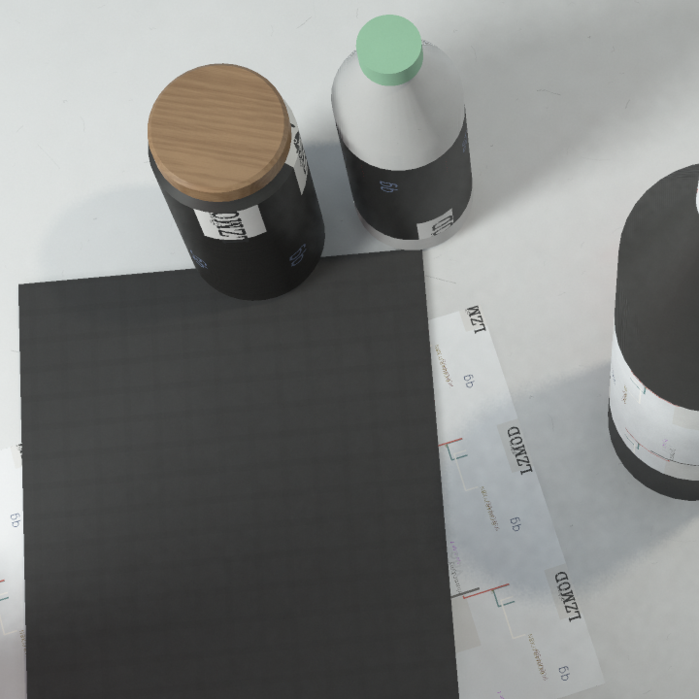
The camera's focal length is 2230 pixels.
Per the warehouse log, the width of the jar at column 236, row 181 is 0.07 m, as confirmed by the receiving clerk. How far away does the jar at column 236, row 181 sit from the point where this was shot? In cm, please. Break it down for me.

True size ≈ 7.0 cm (as stated)
Edge pixels: (170, 210), (304, 153)
Size in the image = √((304 − 170)² + (210 − 153)²) = 146 px
Distance = focal length × true size / size in the image = 2230 × 7.0 / 146 = 106.9 cm
